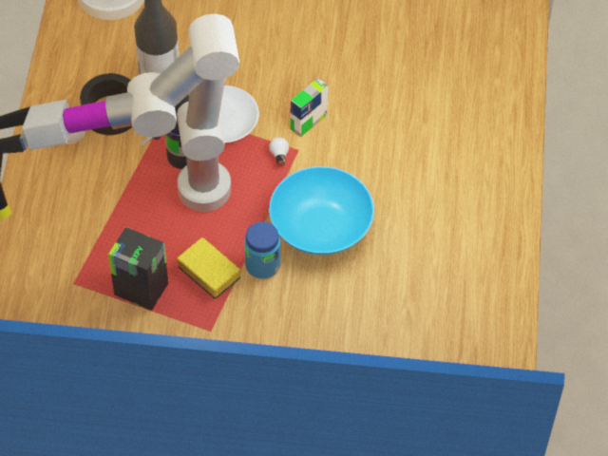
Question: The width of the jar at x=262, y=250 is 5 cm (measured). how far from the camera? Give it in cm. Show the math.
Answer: True size = 5.0 cm (given)
Edges: (245, 250), (279, 250)
Apparent size = 279 - 245 = 34 px
Focal length: about 1770 px
Distance from the camera = focal length * true size / apparent size = 1770 * 5.0 / 34 = 260.3 cm
